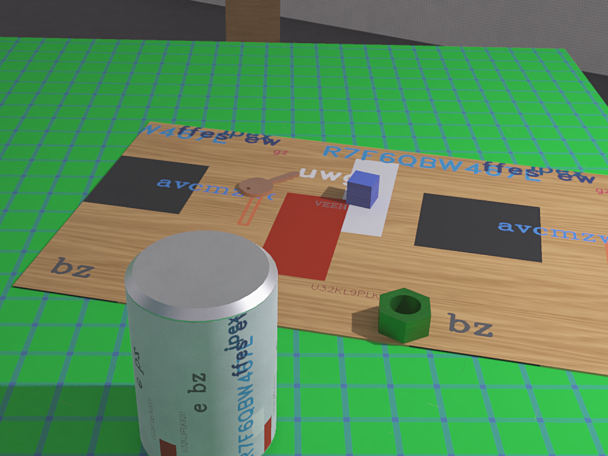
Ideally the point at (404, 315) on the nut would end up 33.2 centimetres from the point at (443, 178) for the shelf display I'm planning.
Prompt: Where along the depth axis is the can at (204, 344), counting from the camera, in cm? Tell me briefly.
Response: 40.5 cm from the camera.

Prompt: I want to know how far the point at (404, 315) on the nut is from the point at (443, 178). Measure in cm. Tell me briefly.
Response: Roughly 21.6 cm in a straight line.

